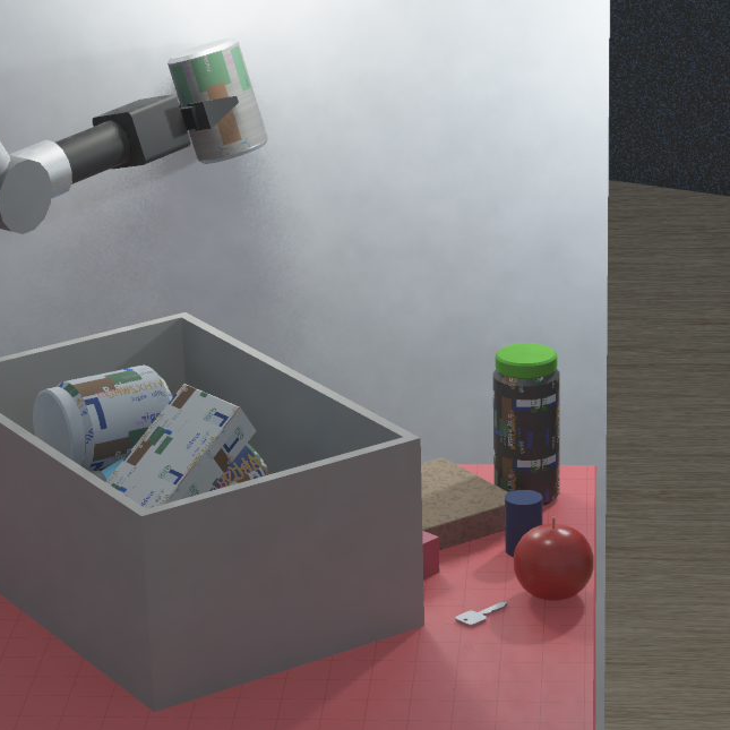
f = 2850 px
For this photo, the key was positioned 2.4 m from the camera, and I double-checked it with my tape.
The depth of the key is 2.4 m.
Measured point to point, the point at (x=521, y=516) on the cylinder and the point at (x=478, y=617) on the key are 0.14 m apart.
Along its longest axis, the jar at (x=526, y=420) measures 0.13 m.
